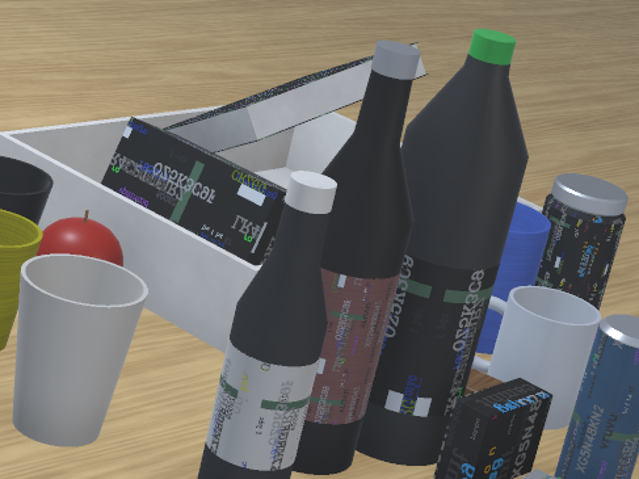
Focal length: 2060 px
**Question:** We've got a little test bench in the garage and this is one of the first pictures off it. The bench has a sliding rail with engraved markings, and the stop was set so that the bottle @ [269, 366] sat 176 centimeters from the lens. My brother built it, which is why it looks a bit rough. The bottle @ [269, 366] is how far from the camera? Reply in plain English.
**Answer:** Along the camera's viewing axis, the bottle @ [269, 366] is 176 centimeters out.

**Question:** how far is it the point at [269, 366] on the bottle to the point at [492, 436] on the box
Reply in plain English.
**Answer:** A string stretched from the point at [269, 366] on the bottle to the point at [492, 436] on the box would measure 29 centimeters.

